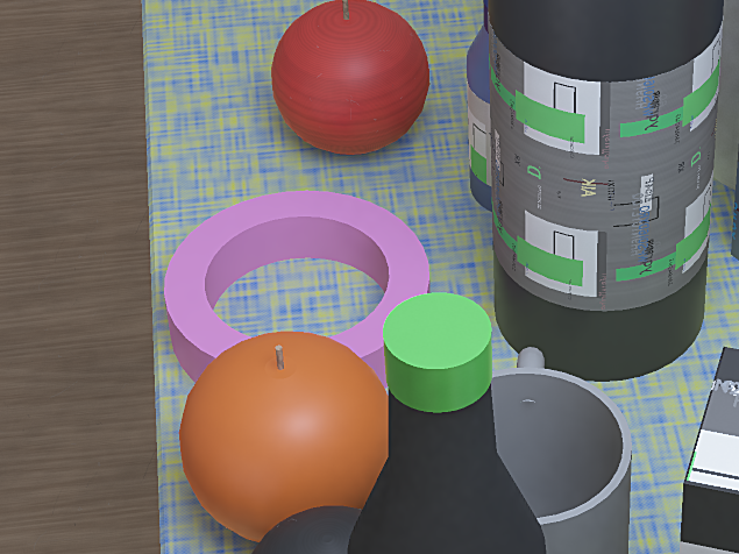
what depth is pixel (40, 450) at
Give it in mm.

1790 millimeters

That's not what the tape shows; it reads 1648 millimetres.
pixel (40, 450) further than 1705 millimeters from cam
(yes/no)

no

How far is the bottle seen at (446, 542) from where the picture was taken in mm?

621 millimeters

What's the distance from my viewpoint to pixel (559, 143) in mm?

798 millimeters

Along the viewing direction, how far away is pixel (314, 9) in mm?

956 millimeters

